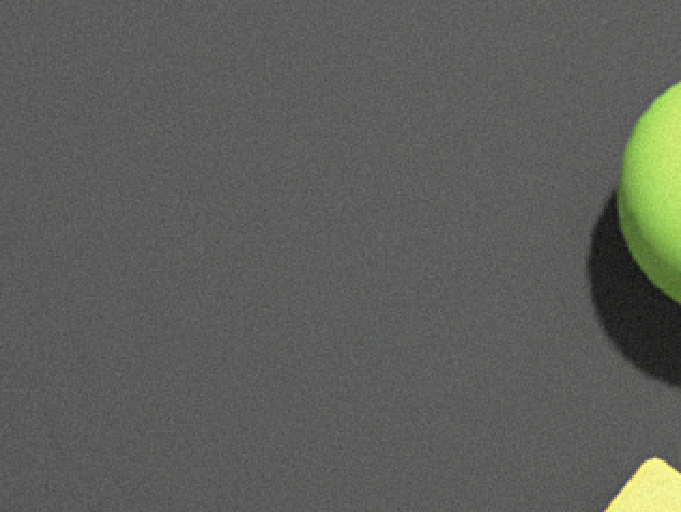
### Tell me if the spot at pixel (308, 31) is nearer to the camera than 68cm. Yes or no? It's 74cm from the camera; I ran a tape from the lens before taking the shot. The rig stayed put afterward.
no

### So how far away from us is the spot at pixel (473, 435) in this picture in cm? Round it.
The camera is 70cm from the spot at pixel (473, 435).

